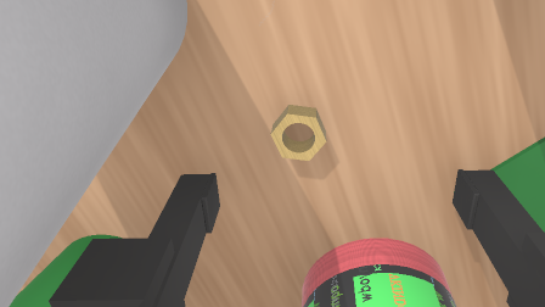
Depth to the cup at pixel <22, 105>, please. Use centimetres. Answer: About 4.4 centimetres from the camera.
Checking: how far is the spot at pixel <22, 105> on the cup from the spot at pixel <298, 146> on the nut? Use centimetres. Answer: Looks like 10.3 centimetres.
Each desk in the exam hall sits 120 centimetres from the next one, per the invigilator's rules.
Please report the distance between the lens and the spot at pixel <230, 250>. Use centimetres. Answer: That's 17.2 centimetres.
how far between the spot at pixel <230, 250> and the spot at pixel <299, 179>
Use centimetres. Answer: That's roughly 4.5 centimetres.
